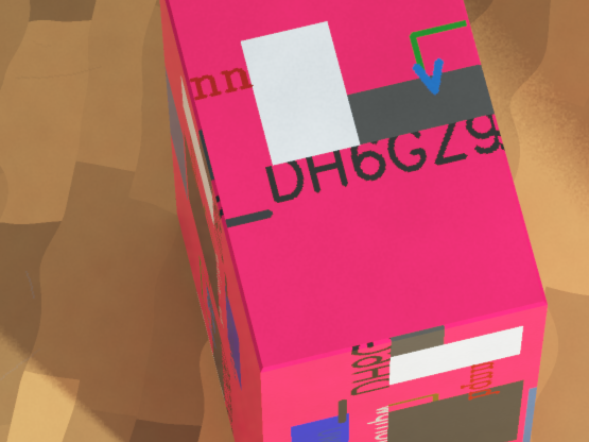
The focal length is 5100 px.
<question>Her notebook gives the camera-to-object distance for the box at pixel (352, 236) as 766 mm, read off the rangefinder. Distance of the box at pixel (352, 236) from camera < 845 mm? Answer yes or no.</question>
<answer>yes</answer>
